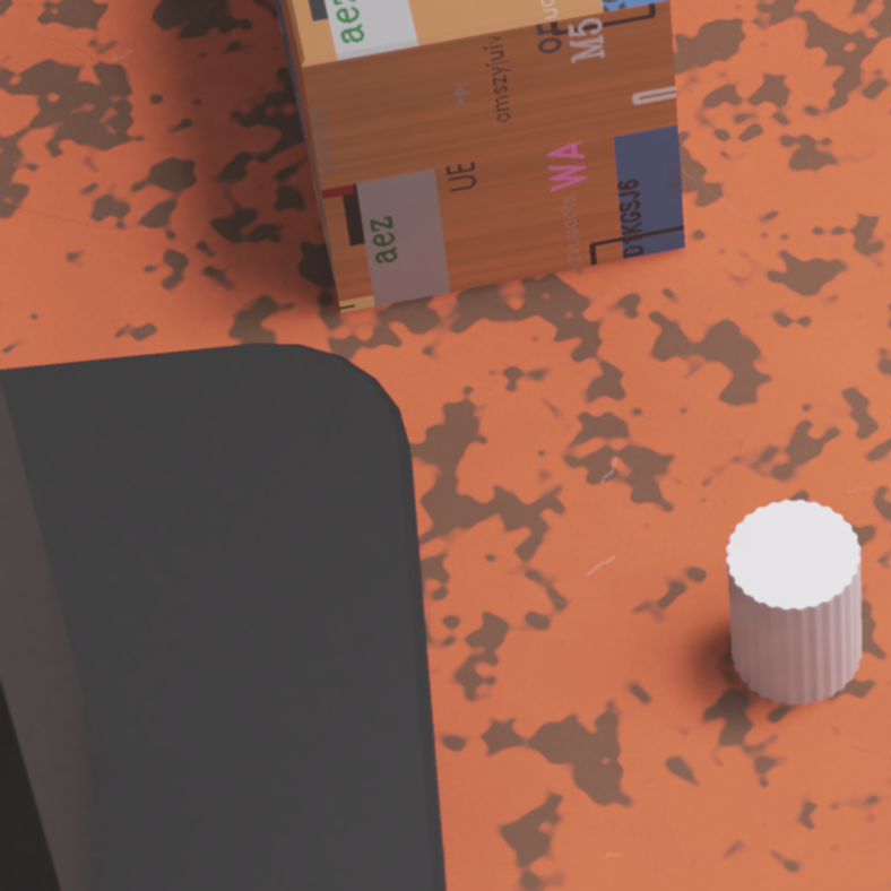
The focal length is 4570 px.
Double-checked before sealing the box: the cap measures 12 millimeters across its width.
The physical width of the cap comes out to 12 millimeters.
